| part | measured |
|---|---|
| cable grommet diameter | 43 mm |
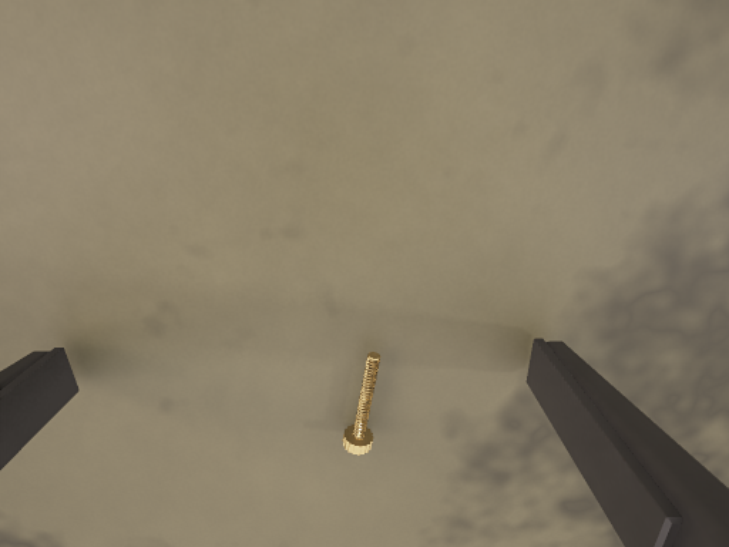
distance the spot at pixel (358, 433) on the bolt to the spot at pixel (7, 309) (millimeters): 82
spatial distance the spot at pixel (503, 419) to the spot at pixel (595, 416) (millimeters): 37
